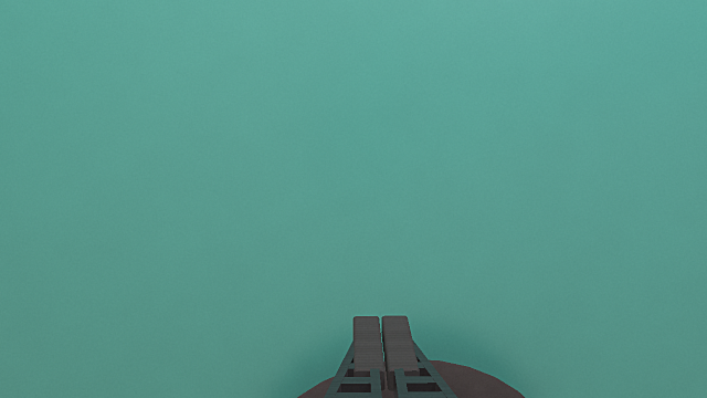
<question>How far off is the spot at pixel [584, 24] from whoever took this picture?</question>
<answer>10.4 inches</answer>
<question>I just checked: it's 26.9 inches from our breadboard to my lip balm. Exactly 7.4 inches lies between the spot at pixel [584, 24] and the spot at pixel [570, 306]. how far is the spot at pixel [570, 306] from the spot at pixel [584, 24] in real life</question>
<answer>7.4 inches</answer>
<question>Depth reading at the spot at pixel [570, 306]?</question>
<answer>12.1 inches</answer>
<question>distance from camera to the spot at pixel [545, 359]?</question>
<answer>12.6 inches</answer>
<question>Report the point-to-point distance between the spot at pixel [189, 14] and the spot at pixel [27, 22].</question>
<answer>3.7 inches</answer>
